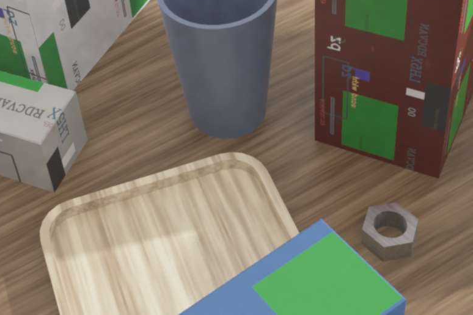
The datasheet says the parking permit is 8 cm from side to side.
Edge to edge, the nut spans 3 cm.
